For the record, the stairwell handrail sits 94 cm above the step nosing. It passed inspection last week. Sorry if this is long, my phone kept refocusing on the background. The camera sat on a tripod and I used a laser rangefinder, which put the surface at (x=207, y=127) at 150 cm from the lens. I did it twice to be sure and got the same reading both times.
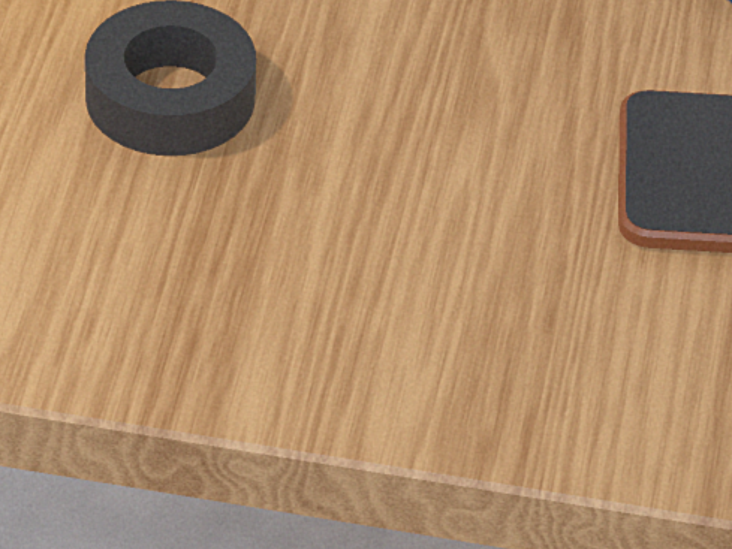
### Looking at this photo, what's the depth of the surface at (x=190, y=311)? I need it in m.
The depth is 1.45 m.

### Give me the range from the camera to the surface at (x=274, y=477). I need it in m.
The depth is 1.41 m.

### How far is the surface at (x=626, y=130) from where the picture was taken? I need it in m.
That's 1.51 m.

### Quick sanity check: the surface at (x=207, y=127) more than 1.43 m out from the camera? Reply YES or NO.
YES

